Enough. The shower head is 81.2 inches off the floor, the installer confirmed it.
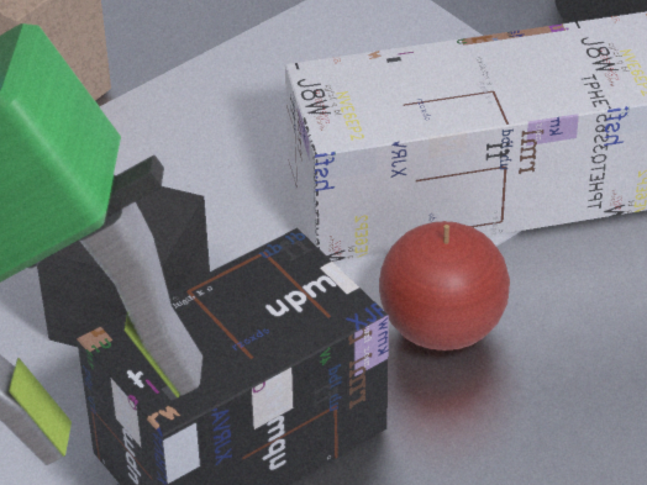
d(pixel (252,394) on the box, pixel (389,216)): 7.1 inches
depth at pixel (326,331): 33.9 inches
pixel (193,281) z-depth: 34.8 inches
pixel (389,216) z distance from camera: 39 inches
